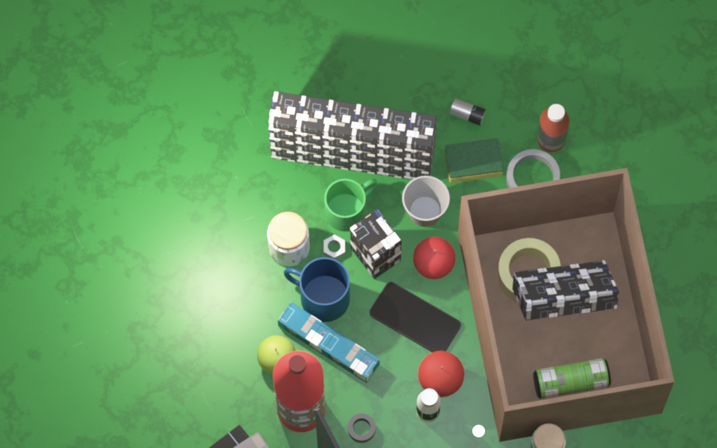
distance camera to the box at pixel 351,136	17 ft
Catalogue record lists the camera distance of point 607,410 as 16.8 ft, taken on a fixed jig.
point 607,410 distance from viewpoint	16.8 ft
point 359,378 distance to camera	17.2 ft
